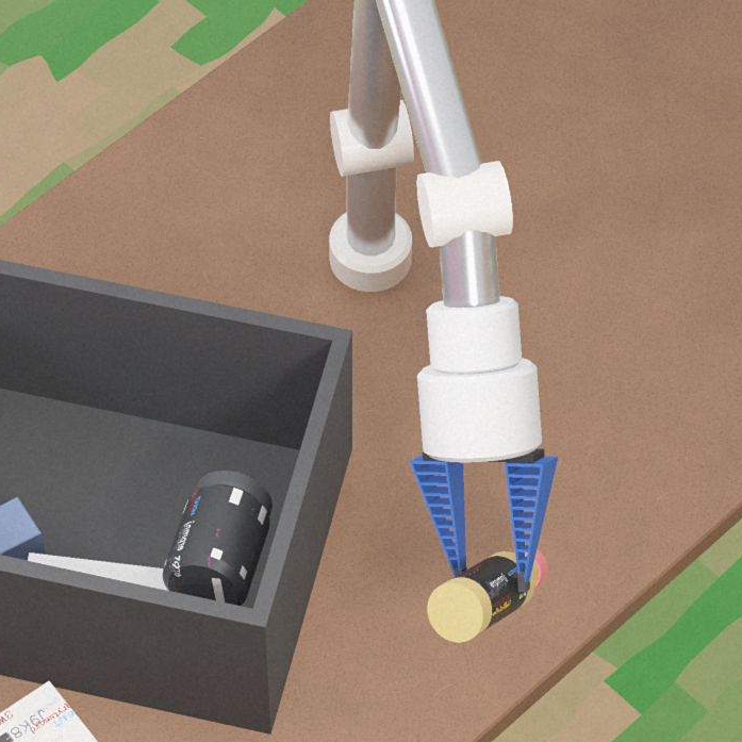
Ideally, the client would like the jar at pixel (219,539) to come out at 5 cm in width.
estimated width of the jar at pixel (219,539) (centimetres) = 6
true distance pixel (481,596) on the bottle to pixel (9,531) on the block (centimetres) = 42
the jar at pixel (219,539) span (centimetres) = 10
